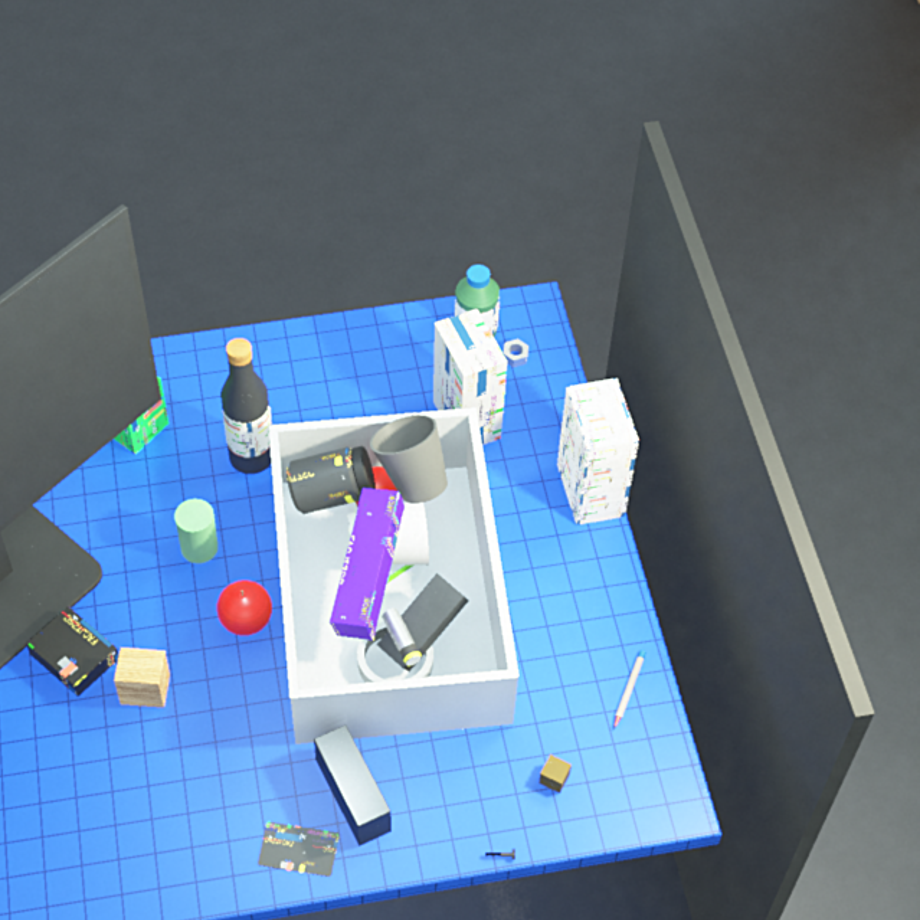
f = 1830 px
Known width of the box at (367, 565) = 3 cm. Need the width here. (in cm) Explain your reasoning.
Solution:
Physical size ≈ 3.0 cm (as stated)
No estimate is needed, so the answer is 3.0 cm.
